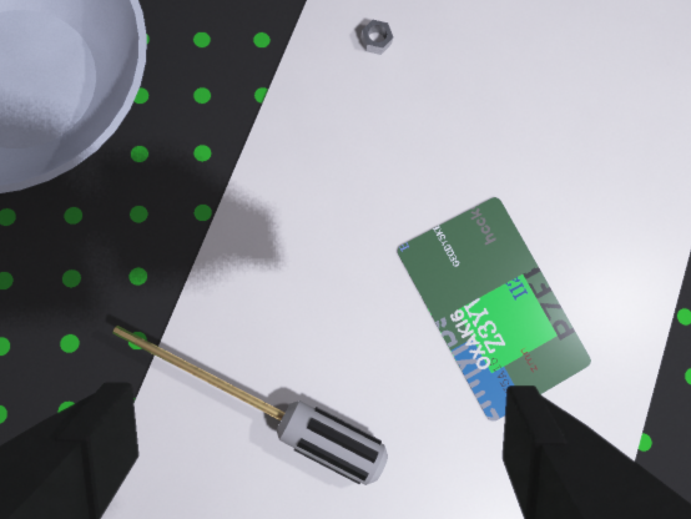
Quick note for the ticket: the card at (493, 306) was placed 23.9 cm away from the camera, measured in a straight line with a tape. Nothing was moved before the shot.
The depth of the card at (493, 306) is 23.9 cm.
